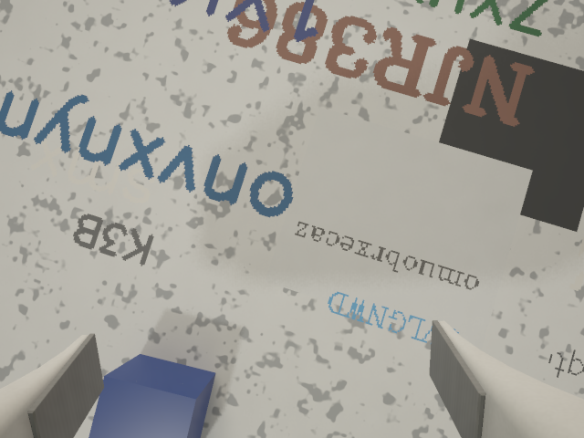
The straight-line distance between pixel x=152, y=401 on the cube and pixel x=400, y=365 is 3.6 in.
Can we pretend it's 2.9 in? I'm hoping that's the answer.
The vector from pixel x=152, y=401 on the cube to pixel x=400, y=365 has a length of 3.6 in.
